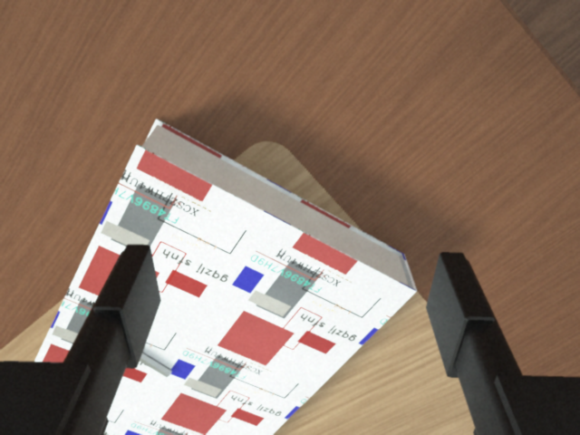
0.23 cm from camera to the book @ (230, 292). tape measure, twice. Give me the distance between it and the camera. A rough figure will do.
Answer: I think there's been a mix-up: it looks like 0.23 m, not 0.23 cm.
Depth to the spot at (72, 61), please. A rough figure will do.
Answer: ~0.2 m
